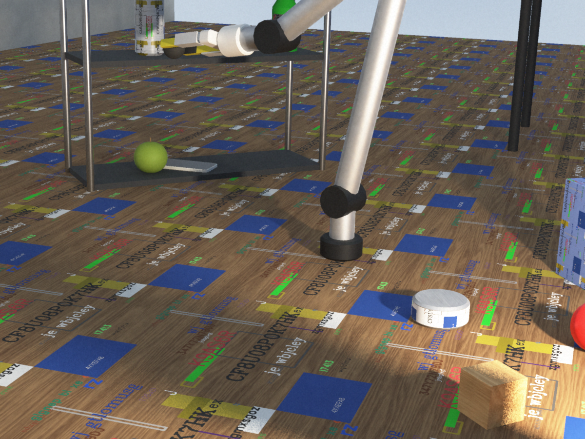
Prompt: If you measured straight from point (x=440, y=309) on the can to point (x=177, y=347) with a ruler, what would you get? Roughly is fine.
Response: Around 38 cm.

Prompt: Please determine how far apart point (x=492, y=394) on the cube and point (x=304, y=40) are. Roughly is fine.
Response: Around 429 cm.

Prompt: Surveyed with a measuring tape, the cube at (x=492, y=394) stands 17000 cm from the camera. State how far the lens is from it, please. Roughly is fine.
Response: Roughly 112 cm. The 17000 cm figure must have the wrong number or unit.

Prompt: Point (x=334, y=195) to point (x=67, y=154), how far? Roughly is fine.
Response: Around 83 cm.

